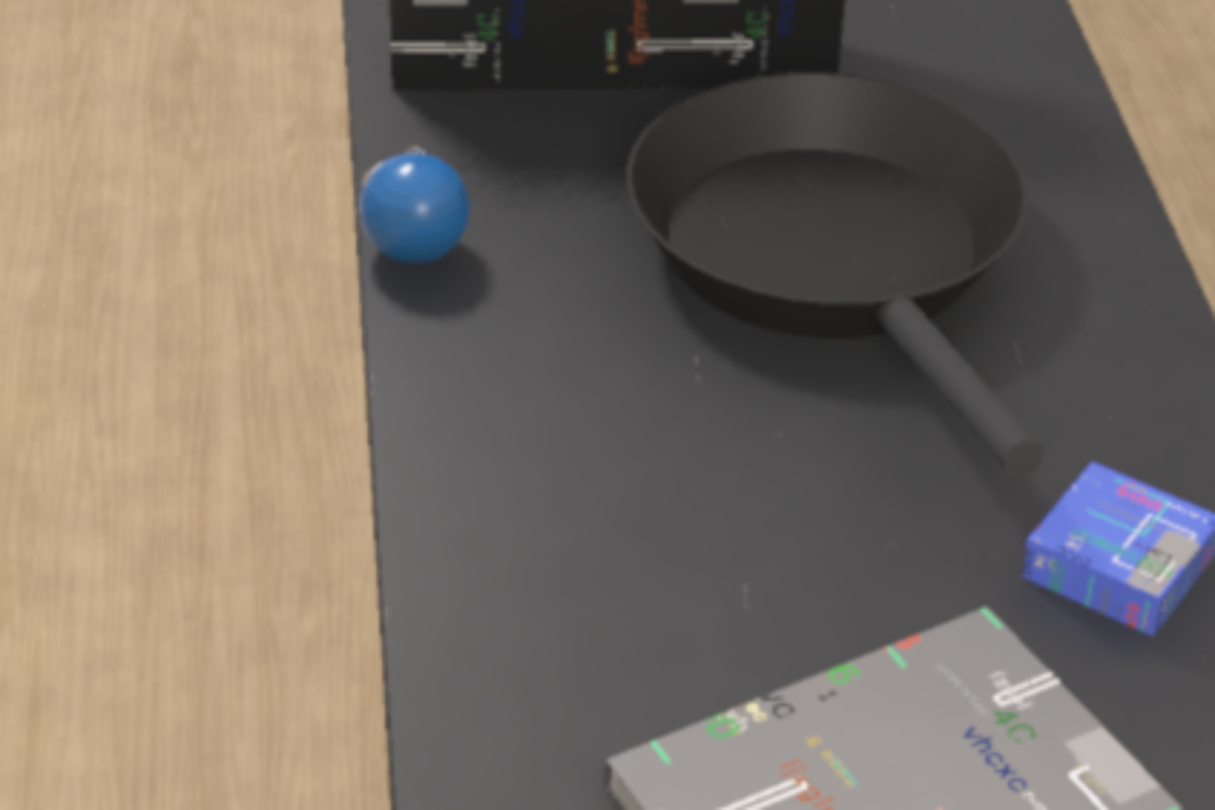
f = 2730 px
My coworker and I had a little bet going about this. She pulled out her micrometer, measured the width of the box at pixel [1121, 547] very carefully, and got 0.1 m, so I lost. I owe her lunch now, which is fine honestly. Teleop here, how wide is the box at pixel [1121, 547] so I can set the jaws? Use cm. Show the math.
Actual size = 10.0 cm (from the question)
Answer: 10.0 cm
